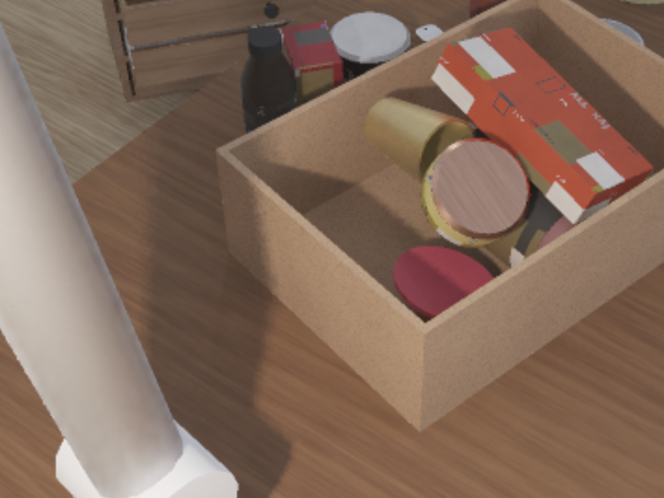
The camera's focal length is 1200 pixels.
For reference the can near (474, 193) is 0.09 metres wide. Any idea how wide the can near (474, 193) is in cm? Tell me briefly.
9 centimetres
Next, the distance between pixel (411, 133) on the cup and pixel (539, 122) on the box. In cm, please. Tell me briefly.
Straight line: 10.6 centimetres.
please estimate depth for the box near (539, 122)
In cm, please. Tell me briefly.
97.7 centimetres from the camera.
